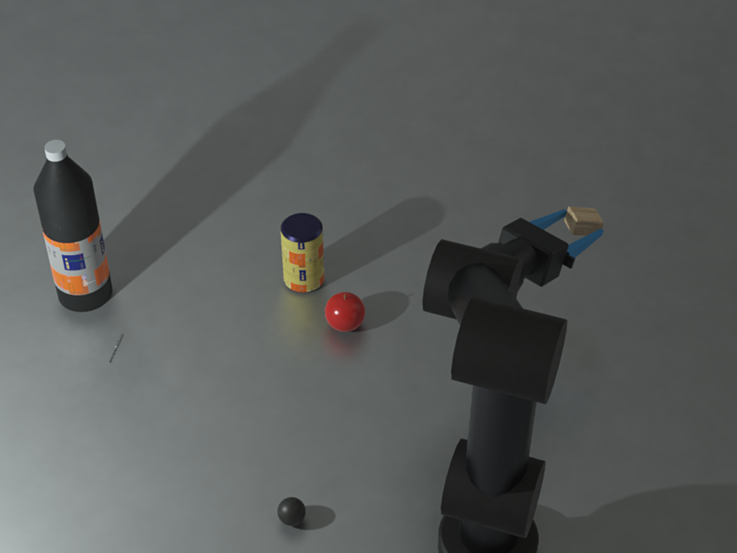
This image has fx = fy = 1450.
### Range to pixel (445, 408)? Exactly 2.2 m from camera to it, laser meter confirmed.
2.2 m

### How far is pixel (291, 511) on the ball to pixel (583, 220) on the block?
Around 0.63 m

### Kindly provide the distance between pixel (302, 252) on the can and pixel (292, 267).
Around 0.04 m

